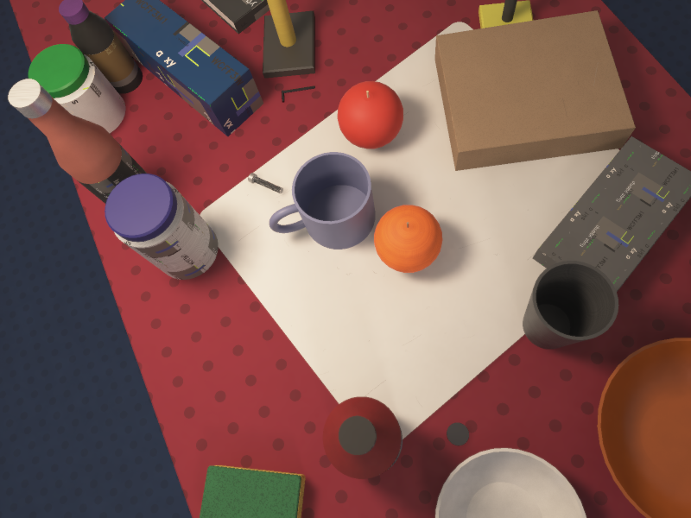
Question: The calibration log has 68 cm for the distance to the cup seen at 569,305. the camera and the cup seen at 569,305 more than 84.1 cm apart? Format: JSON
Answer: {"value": false}

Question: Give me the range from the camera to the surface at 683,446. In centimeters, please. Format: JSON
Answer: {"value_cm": 63.6}

